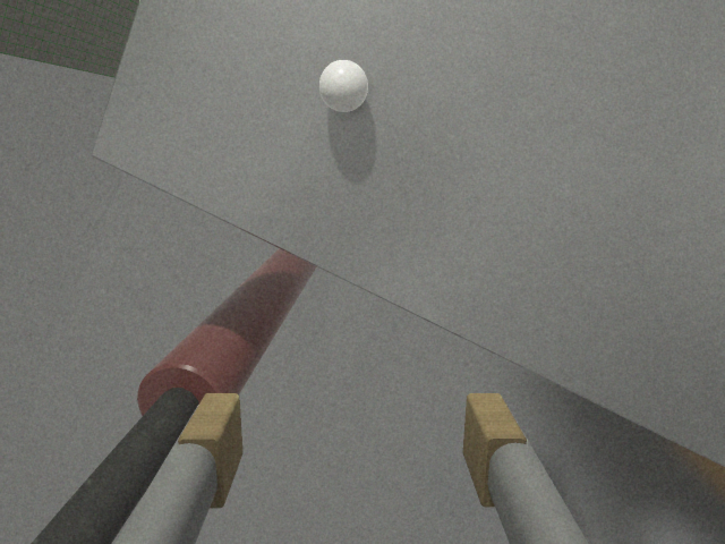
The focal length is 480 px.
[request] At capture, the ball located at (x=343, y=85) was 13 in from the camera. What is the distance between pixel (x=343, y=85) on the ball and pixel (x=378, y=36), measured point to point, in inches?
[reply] 2.2
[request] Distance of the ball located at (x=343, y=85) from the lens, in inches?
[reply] 13
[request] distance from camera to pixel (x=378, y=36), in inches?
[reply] 13.9
